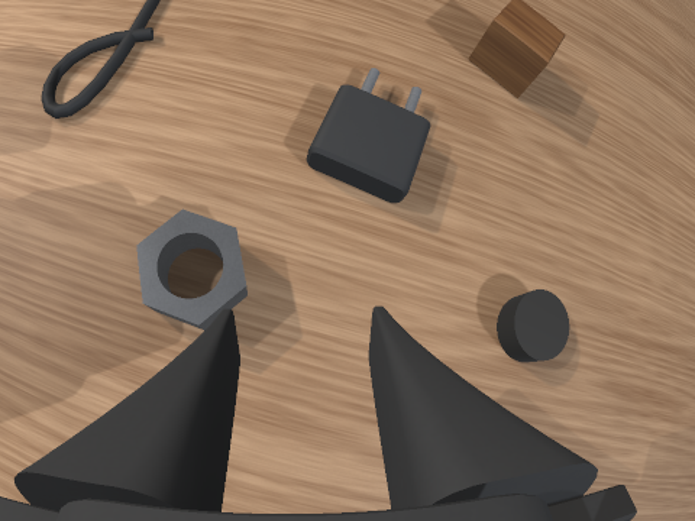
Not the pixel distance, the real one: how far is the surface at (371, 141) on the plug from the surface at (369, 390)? 8.6 cm
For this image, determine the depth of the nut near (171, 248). 13 cm
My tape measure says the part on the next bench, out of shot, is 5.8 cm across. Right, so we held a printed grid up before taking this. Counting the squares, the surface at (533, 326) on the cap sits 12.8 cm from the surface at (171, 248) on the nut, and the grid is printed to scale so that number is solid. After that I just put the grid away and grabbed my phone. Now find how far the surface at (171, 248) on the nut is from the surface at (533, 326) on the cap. 12.8 cm
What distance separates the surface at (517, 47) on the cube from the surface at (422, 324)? 12.8 cm
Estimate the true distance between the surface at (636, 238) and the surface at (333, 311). 16 cm
